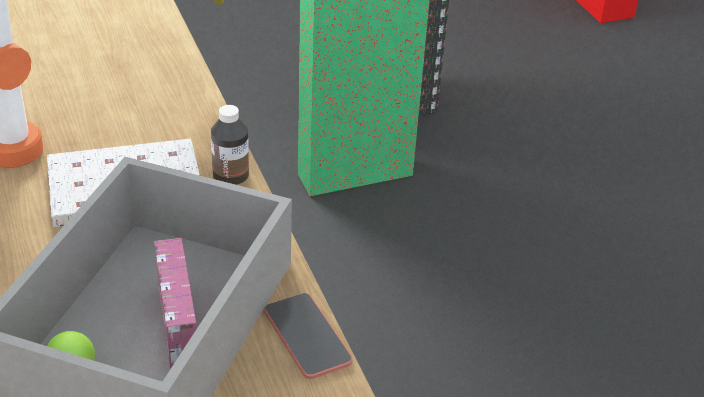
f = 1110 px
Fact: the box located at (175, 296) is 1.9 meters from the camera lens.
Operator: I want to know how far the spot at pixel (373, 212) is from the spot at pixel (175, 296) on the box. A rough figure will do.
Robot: 2 meters
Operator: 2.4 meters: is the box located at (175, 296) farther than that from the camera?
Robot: no
